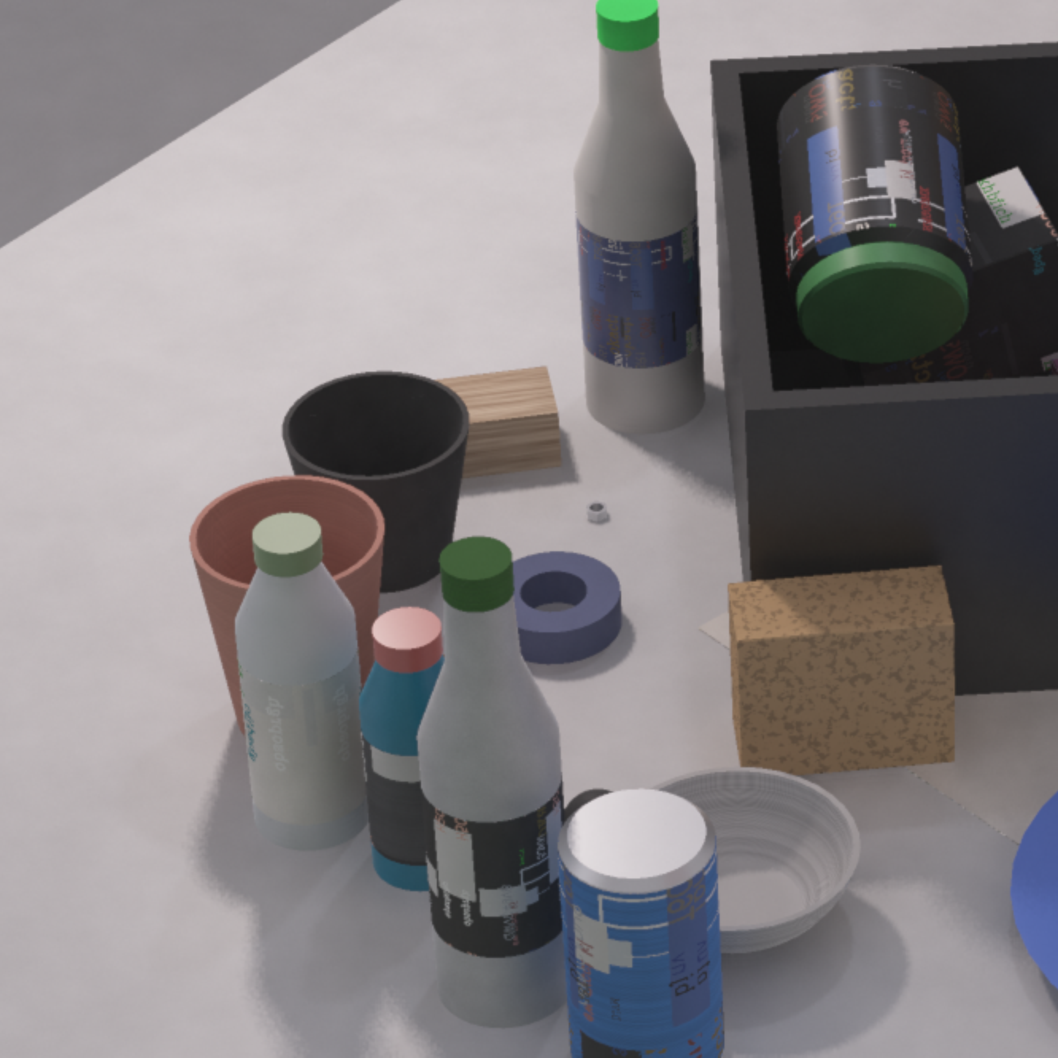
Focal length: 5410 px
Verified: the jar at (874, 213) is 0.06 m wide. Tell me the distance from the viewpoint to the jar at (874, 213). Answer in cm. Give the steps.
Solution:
Actual size ≈ 6.0 cm (from the question)
Opposite edges: (783, 220), (965, 207)
Size in pixels = sqrt((965 - 783)^2 + (220 - 207)^2) = 182 px
Distance = focal length * actual size / size in pixels = 5410 * 6.0 / 182 = 178.4 cm
